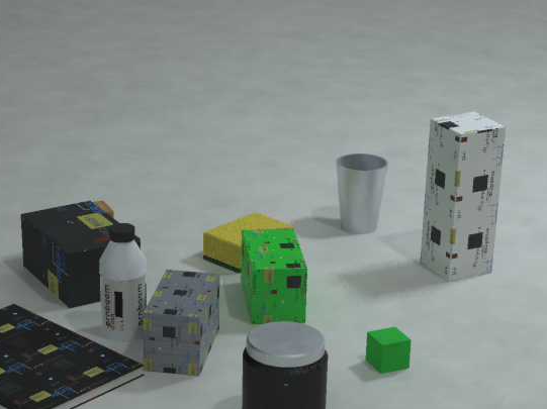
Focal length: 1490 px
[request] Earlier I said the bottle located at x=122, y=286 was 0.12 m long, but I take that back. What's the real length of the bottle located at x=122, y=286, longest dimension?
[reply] 0.14 m
